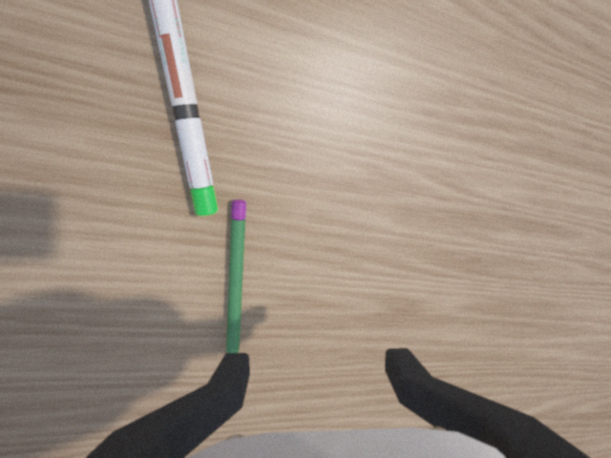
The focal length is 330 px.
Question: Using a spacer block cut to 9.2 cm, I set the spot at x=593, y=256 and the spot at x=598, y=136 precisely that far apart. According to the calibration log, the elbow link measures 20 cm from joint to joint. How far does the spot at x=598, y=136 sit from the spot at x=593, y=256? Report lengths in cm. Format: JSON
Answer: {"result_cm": 9.2}

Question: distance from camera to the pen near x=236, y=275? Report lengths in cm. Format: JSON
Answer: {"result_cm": 16.3}

